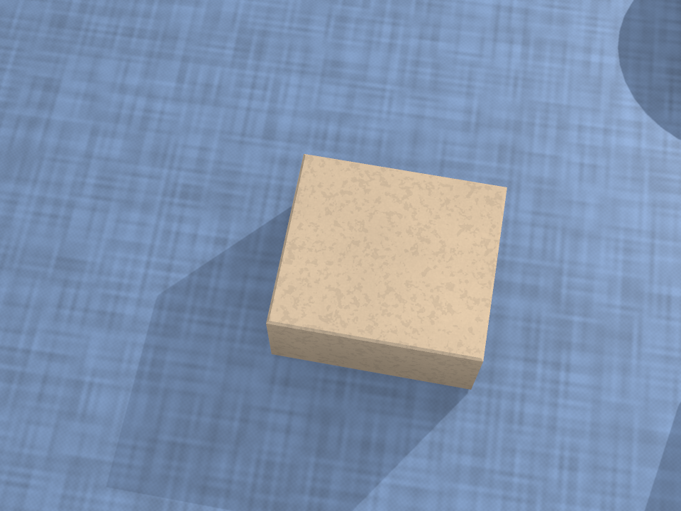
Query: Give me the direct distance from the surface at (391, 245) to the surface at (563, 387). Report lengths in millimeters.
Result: 79
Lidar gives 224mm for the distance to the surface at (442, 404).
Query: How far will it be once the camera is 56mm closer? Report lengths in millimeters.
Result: 168
